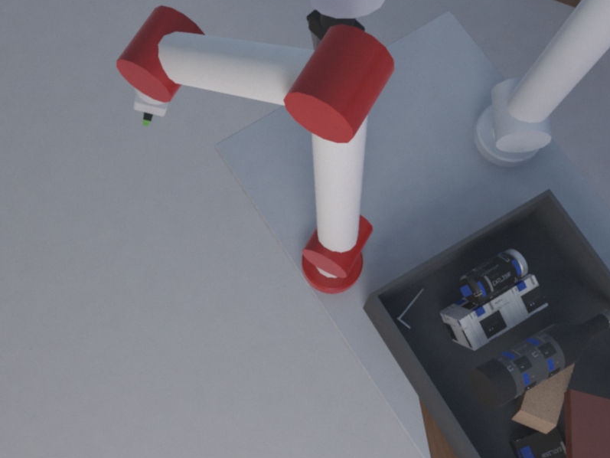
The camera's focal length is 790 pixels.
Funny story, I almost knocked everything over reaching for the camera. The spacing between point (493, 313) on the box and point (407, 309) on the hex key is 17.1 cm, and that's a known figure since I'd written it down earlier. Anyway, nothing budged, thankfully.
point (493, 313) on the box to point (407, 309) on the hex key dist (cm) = 17.1
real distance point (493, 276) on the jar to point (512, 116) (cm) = 32.3
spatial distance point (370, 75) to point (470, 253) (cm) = 78.9
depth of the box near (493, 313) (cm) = 145.5
